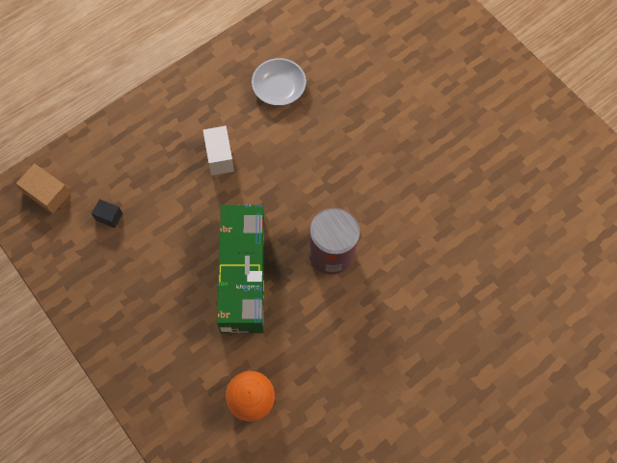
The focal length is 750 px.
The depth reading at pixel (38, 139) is 88 inches.
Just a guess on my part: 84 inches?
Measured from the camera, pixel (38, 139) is 88 inches away.
